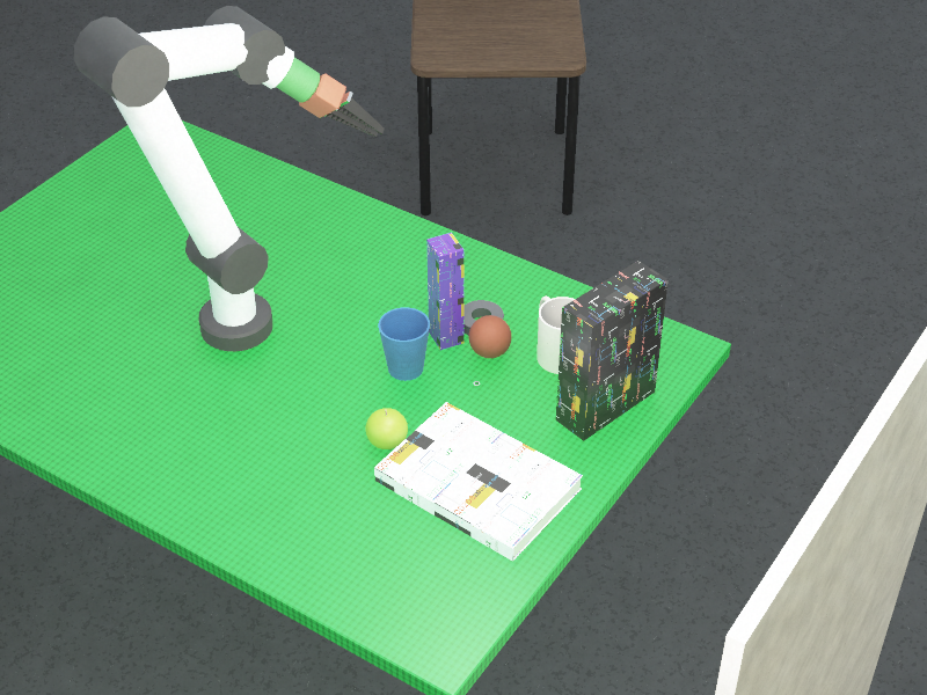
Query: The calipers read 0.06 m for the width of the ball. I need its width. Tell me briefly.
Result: I'll go with the given 0.06 m.
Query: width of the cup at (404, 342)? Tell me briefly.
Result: 0.06 m wide.
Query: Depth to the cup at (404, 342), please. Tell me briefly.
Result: The camera is 2.1 m from the cup at (404, 342).
